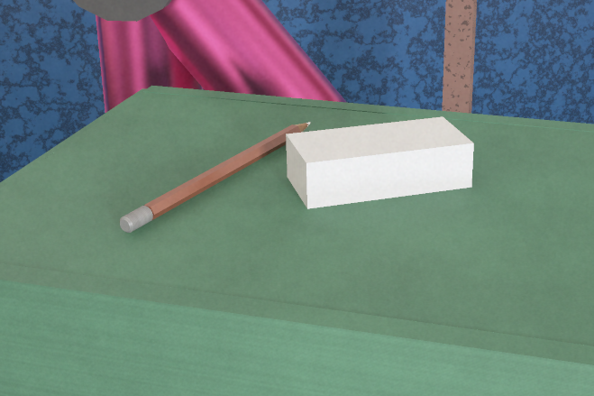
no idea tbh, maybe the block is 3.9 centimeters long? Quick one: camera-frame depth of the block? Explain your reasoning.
Physical size ≈ 8.5 cm
Opposite edges: (288, 172), (472, 151)
Apparent size = √((472 − 288)² + (172 − 151)²) = 185 px
Focal length ≈ 980 px
Depth = focal length × physical size / apparent size = 980 × 8.5 / 185 = 45.0 cm
